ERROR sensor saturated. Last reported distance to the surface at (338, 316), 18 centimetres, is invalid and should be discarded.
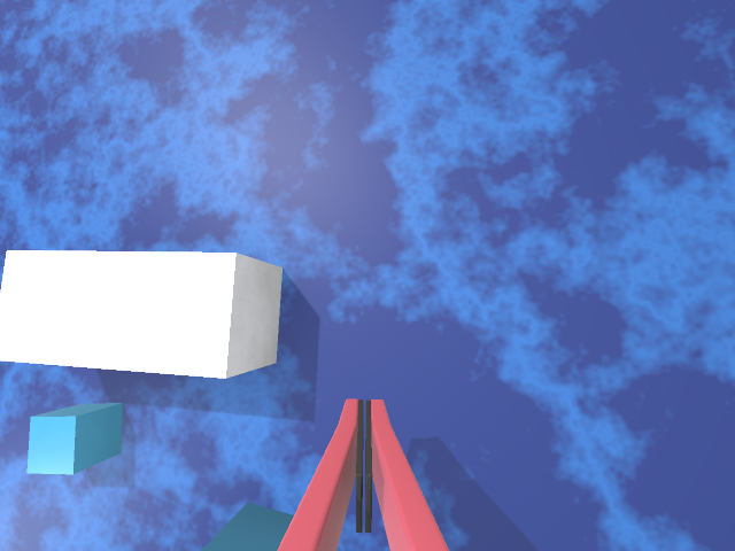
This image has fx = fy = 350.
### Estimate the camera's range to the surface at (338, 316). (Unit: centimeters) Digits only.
20.5

